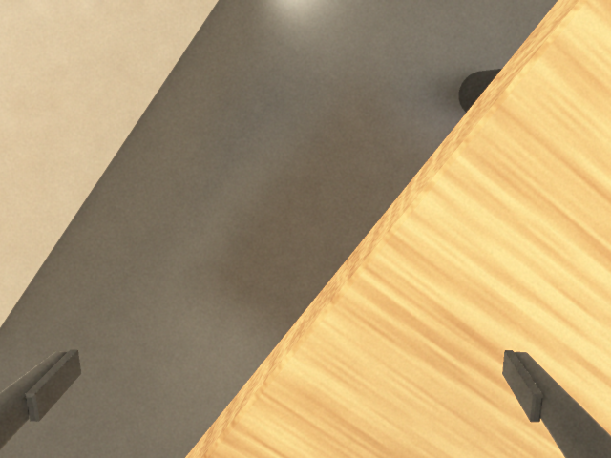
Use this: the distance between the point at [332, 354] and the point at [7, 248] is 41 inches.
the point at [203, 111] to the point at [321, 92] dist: 12 inches
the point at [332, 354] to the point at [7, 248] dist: 41 inches
